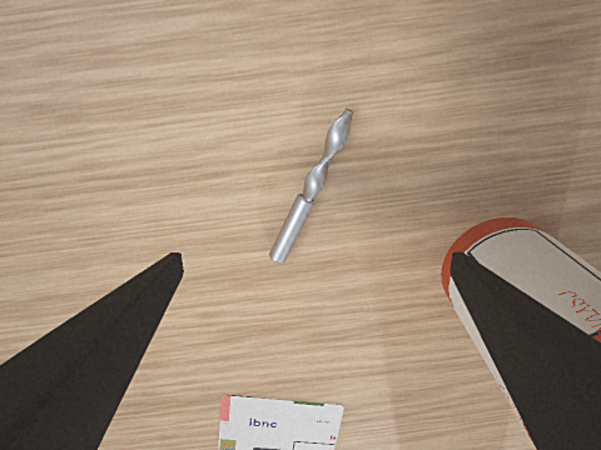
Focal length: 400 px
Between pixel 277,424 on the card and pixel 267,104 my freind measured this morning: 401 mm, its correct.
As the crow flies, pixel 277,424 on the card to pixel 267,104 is 401 mm.
